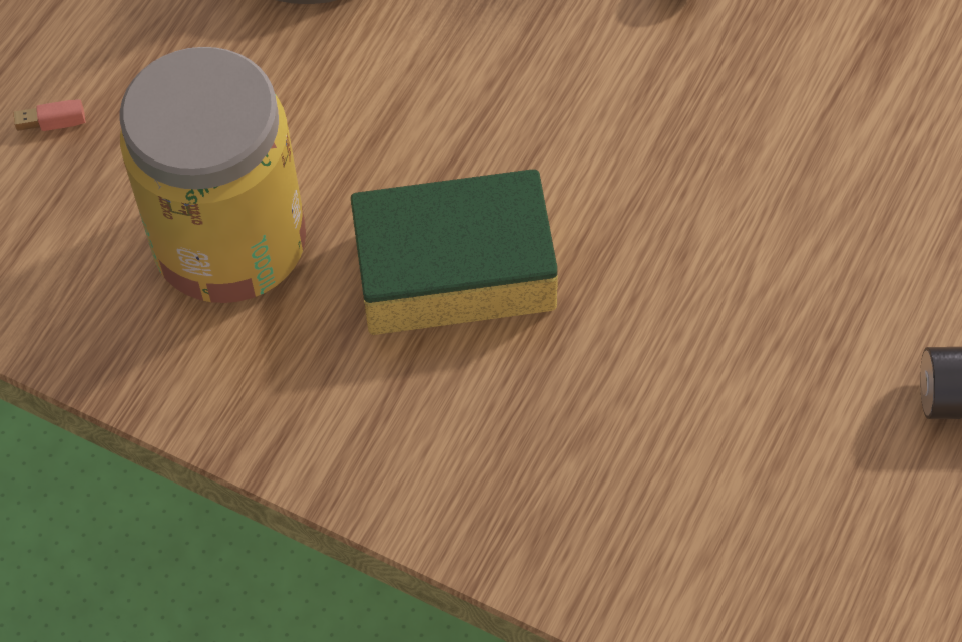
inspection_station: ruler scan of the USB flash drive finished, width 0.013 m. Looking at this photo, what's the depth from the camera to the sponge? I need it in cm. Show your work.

True size ~ 9.0 cm
Edges: (358, 264), (551, 238)
Size in pixels = sqrt((551 - 358)**2 + (264 - 238)**2) = 195 px
Focal length ~ 2030 px
Distance = focal length * true size / size in pixels = 2030 * 9.0 / 195 = 93.7 cm
